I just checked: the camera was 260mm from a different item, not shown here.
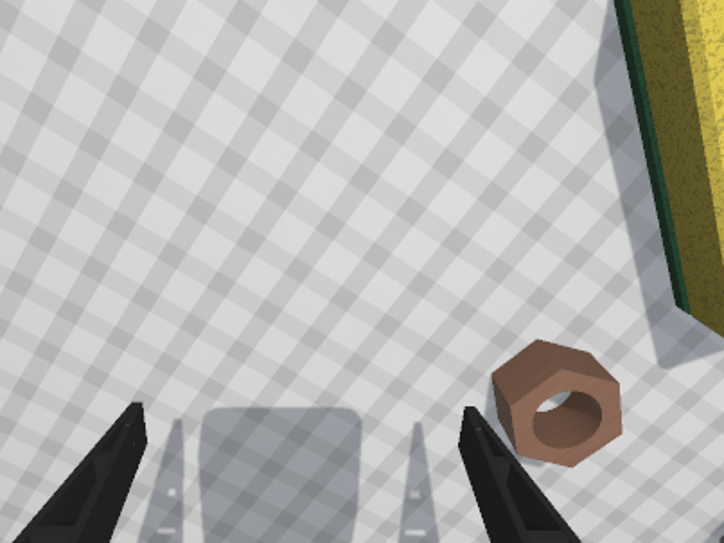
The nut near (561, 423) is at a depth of 175mm.
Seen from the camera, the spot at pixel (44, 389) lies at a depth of 159mm.
